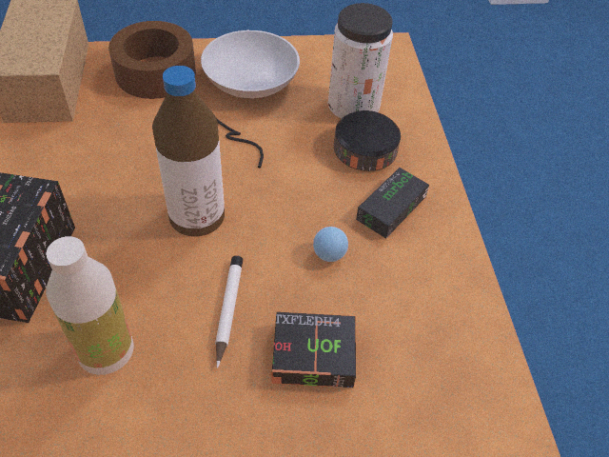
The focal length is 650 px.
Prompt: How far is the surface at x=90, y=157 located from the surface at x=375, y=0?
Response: 2.2 m

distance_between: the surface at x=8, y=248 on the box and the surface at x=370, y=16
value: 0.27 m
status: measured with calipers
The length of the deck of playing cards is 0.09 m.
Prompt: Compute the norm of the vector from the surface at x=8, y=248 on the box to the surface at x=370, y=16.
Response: Using the given value, 0.27 m.

